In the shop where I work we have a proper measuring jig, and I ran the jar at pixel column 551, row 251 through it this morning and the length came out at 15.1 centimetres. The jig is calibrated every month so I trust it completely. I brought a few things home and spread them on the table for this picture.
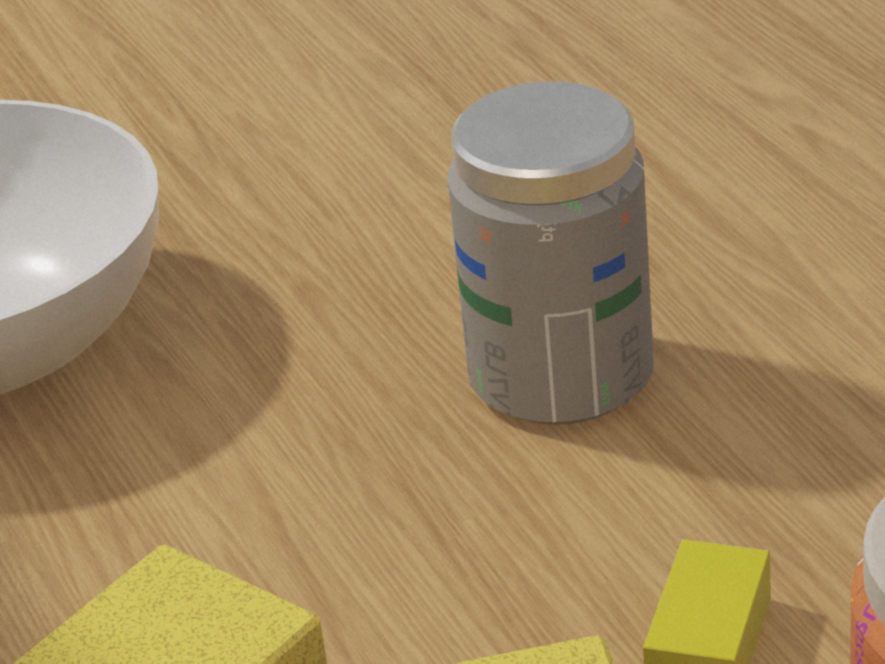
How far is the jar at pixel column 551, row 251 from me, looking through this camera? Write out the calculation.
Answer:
Real size ≈ 15.1 cm (given)
Edges: (541, 82), (559, 423)
Size in the image = sqrt((559 - 541)^2 + (423 - 82)^2) = 341 px
Focal length ≈ 2480 px
Depth = focal length * real size / size in the image = 2480 * 15.1 / 341 = 109.8 cm
